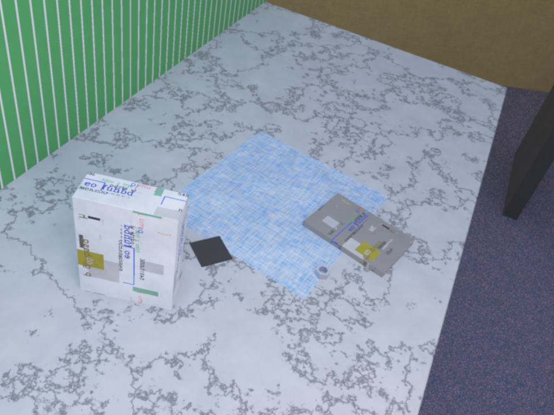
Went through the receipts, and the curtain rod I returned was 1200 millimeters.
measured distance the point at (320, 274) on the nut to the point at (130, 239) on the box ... 372 millimeters
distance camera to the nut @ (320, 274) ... 1069 millimeters
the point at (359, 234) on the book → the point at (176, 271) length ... 418 millimeters
